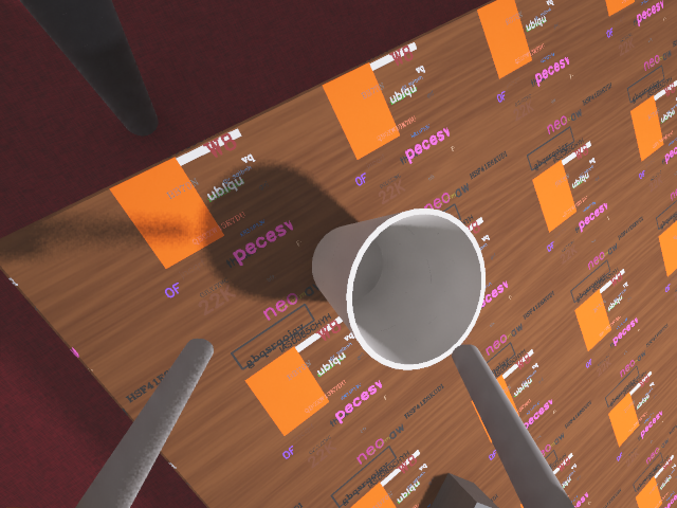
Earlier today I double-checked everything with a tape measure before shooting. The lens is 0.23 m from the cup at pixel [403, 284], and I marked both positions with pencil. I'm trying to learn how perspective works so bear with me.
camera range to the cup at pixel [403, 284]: 0.23 m.
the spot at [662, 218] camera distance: 0.37 m.
